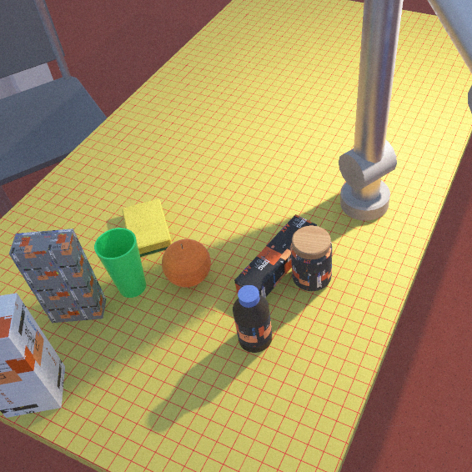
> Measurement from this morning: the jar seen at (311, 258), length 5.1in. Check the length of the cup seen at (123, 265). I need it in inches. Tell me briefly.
5.6in end to end.
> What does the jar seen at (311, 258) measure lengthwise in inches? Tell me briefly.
Using the given value, 5.1in.
